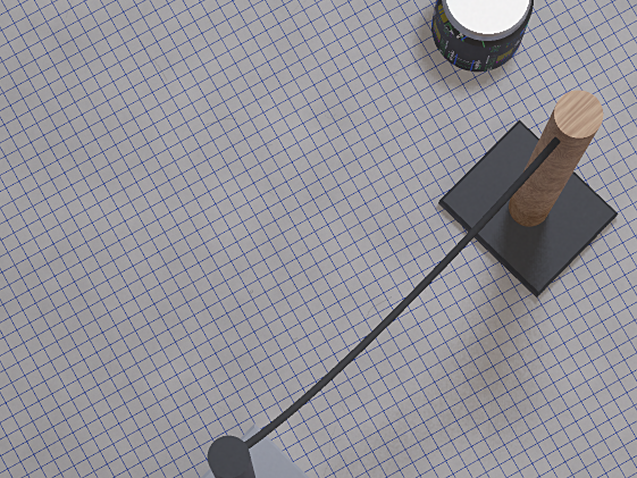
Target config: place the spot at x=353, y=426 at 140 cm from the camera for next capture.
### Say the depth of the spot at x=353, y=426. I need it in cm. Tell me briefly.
I'd estimate 176 cm.

